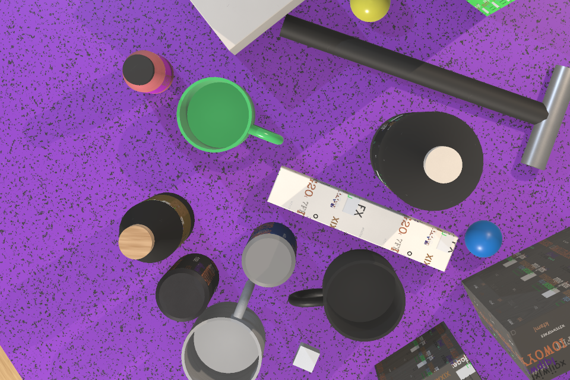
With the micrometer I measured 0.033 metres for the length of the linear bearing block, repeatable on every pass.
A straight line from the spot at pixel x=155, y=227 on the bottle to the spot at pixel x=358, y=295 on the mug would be 0.283 metres long.
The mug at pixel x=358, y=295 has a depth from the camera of 1.25 metres.
